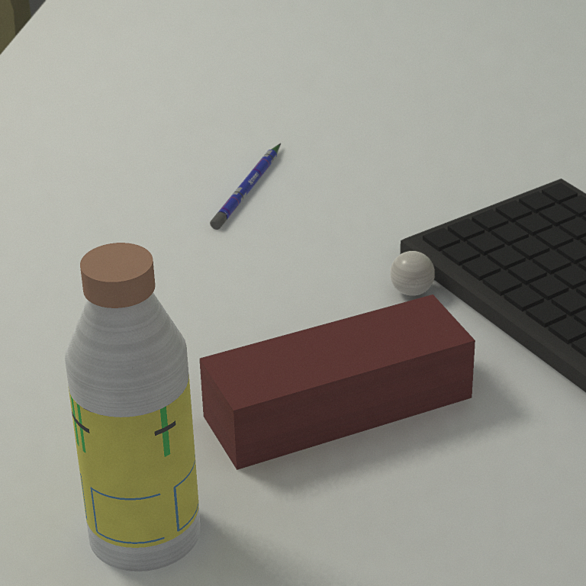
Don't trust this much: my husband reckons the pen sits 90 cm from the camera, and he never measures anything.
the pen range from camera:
96 cm
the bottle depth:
63.4 cm
